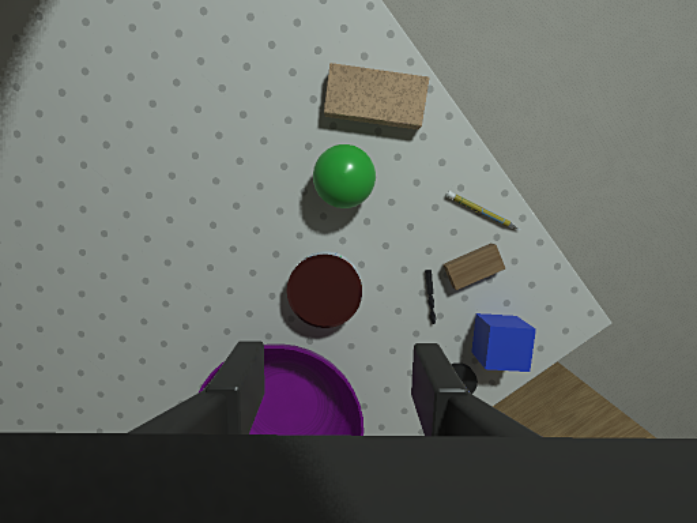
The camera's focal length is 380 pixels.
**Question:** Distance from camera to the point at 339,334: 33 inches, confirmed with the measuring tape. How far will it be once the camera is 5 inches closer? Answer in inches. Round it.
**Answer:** 28

